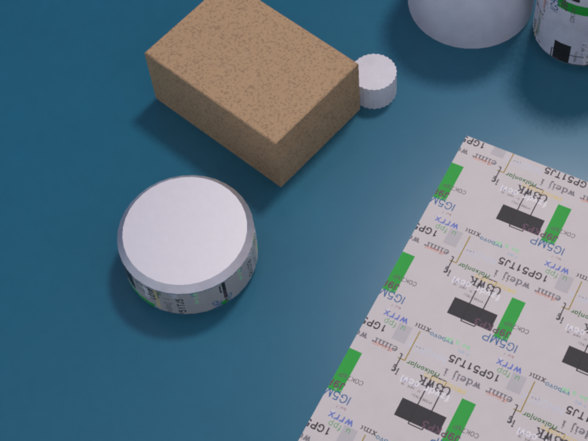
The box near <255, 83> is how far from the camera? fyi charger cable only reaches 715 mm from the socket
831 mm
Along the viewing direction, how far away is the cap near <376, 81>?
864 mm
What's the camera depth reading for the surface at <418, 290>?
804 mm
